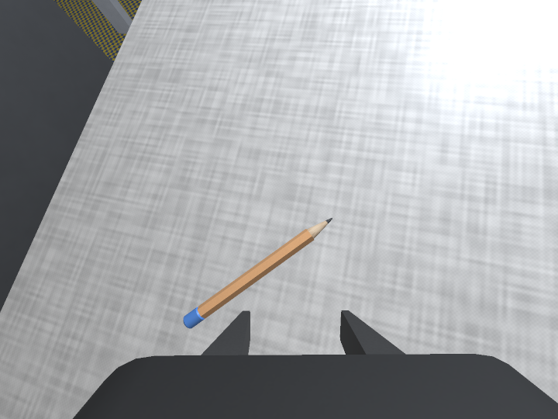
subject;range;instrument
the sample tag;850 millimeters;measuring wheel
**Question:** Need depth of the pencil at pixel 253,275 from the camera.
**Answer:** 157 millimeters

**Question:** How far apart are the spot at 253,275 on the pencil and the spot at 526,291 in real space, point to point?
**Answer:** 157 millimeters

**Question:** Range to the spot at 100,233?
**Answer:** 191 millimeters

